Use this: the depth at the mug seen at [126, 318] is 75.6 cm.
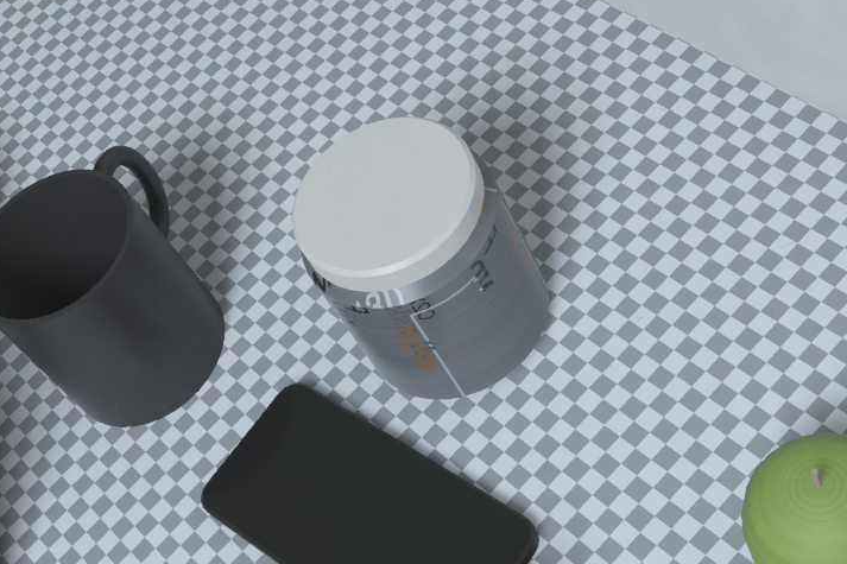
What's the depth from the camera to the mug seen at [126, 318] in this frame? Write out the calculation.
Depth = 75.6 cm, as given
Answer: 75.6 cm
